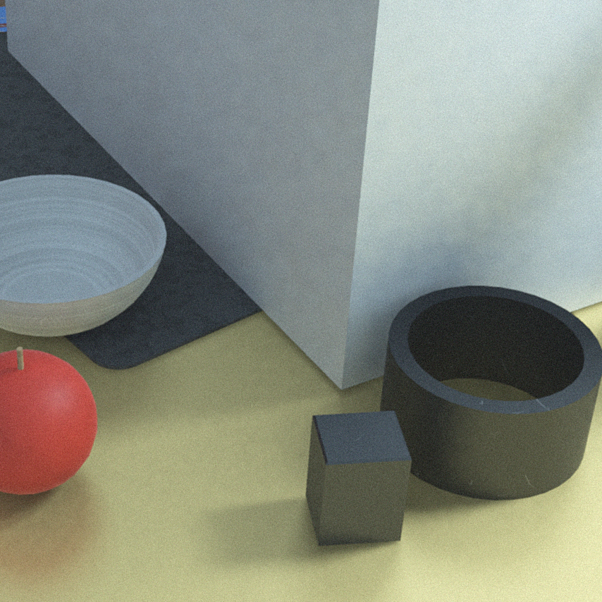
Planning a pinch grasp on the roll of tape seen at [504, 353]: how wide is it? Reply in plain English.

The roll of tape seen at [504, 353] has a width of 9 centimeters.

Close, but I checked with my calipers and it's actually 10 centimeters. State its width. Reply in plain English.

Width-wise, the roll of tape seen at [504, 353] comes in at 10 centimeters.

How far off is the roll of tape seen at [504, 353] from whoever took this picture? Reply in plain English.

Relative to the camera, the roll of tape seen at [504, 353] sits at a depth of 78 centimeters.

